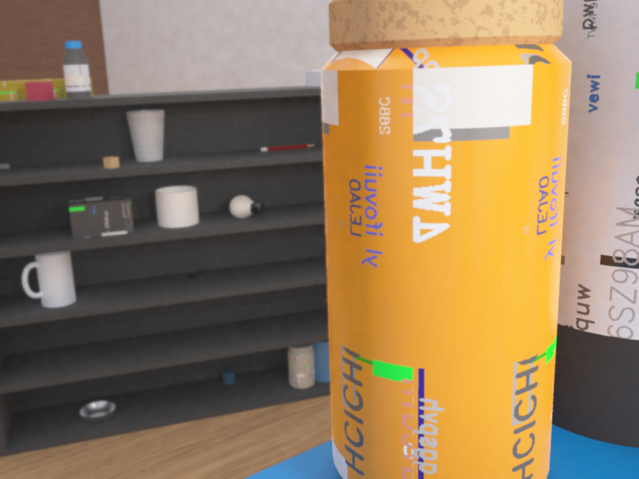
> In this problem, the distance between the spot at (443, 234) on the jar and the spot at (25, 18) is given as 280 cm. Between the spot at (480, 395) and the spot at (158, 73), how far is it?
I get 288.2 cm.
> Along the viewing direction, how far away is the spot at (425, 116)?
The depth is 12.5 cm.
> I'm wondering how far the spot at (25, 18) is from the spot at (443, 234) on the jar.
280 cm
